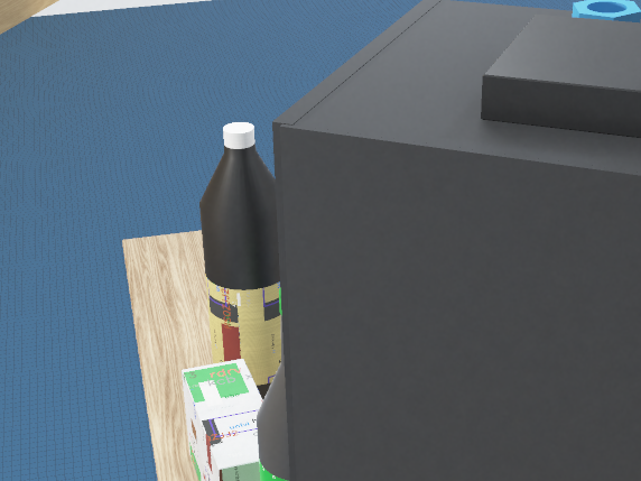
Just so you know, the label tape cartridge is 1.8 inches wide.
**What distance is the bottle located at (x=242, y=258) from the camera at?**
46.8 inches

